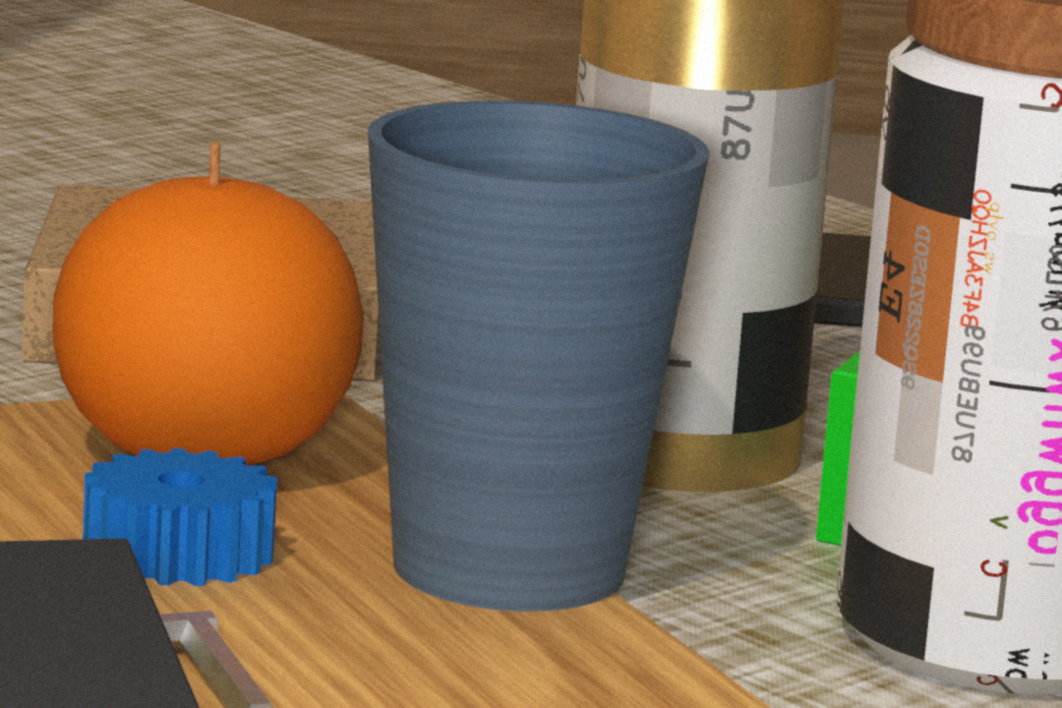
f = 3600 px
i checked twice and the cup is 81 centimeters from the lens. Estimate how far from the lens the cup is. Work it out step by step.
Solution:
Depth = 81.0 cm, as given
There's nothing to calculate: the depth is 81.0 cm.
